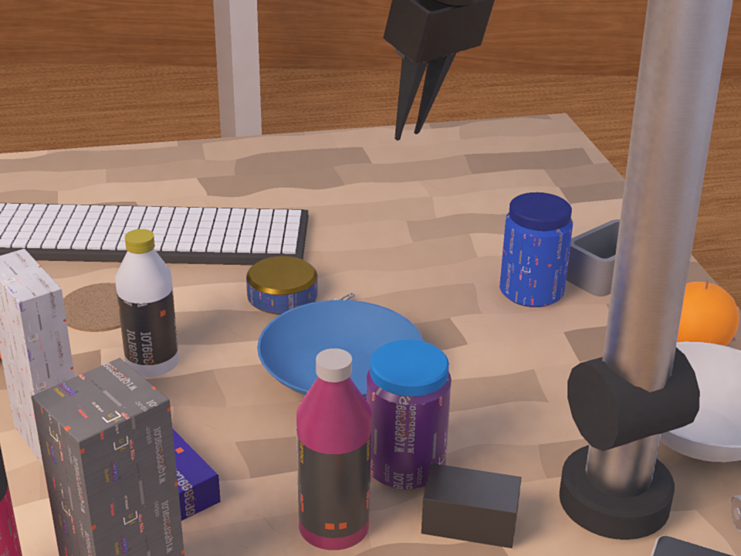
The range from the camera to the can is 133.4 cm.
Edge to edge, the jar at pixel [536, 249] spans 7.6 cm.
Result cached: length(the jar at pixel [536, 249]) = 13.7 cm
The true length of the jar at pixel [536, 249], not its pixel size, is 13.7 cm.
